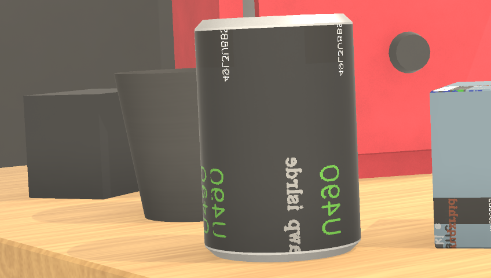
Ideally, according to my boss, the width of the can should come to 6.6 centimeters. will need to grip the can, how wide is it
About 7.2 centimeters.

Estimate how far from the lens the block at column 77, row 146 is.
About 85.4 centimeters.

